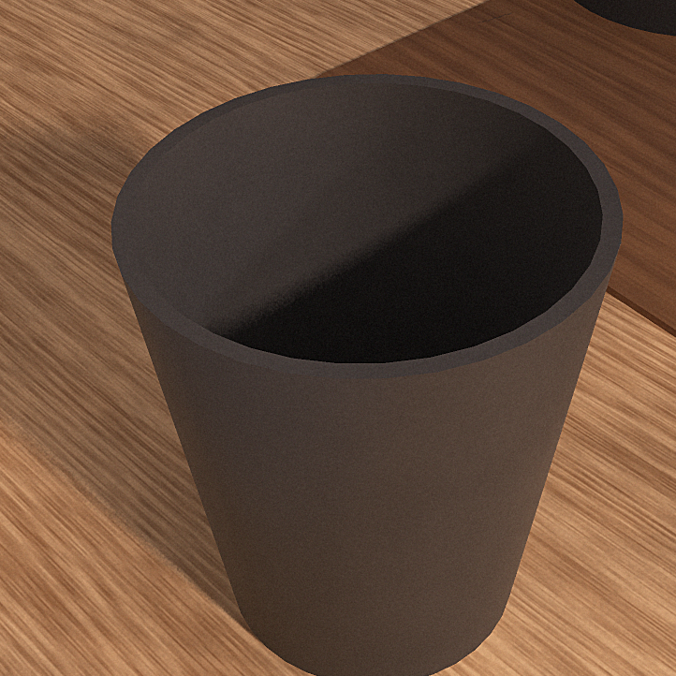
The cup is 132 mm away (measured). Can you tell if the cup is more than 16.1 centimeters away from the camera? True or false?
false
